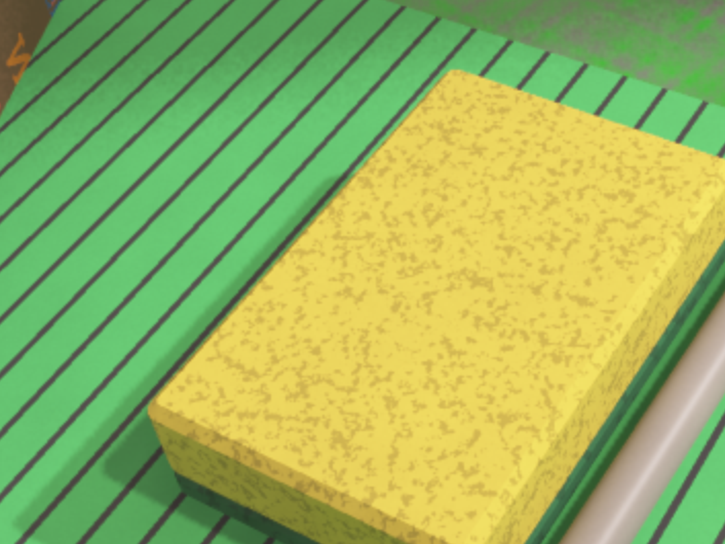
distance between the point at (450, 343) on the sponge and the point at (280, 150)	9 centimeters
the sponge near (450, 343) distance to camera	24.2 centimeters
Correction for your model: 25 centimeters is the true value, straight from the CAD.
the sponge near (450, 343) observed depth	25 centimeters
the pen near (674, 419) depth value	25.1 centimeters
